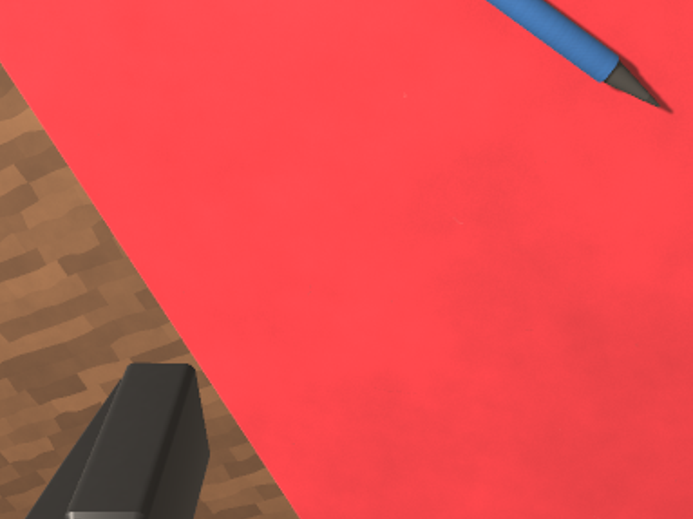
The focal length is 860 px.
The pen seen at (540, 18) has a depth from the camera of 11 in.
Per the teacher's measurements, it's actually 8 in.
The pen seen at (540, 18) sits 8 in from the camera.
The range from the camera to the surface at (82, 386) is 47 in.
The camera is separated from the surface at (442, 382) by 11 in.
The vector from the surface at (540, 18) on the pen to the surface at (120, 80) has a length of 5 in.
